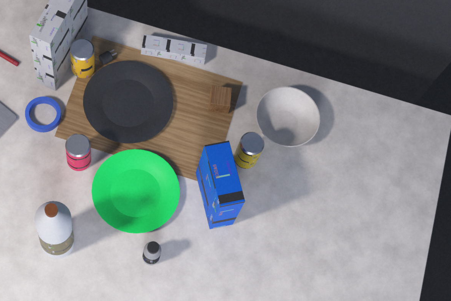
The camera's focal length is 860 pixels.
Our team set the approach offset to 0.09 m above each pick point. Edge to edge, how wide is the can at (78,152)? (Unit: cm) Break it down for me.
Depth ≈ 222.9 cm
Edges: (66, 152), (90, 151)
Apparent size = √((90 - 66)² + (152 - 151)²) = 24 px
Physical size = depth · apparent size / focal length = 222.9 · 24 / 860 = 6.2 cm
